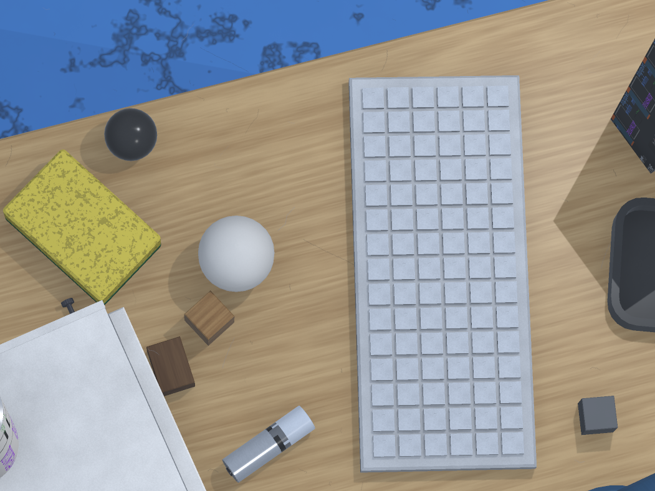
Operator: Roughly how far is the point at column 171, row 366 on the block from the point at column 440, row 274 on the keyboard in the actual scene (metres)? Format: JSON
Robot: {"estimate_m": 0.21}
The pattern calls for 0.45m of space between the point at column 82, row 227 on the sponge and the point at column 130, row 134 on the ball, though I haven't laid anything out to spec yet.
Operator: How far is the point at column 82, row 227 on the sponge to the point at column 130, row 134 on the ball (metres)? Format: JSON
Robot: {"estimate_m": 0.08}
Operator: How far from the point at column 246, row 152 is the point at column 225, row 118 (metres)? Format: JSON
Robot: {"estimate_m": 0.03}
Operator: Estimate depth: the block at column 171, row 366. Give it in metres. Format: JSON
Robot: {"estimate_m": 1.94}
